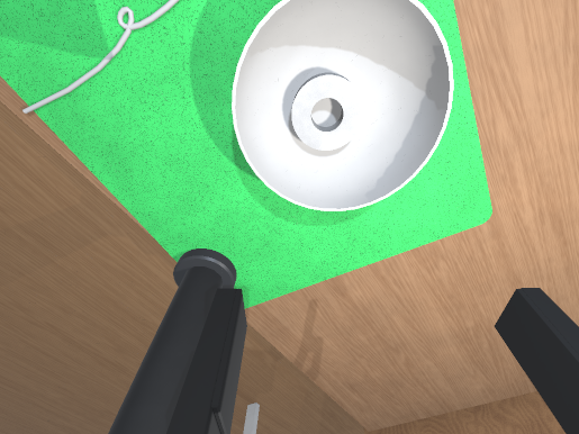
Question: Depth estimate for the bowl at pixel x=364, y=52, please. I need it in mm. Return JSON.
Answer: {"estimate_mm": 290}

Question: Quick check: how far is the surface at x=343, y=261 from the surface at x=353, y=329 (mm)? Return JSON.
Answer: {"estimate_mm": 159}

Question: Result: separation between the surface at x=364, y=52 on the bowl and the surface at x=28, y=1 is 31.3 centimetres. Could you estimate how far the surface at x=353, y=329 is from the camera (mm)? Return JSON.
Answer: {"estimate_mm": 507}

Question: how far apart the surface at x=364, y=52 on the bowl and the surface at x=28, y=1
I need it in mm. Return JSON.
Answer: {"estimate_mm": 313}

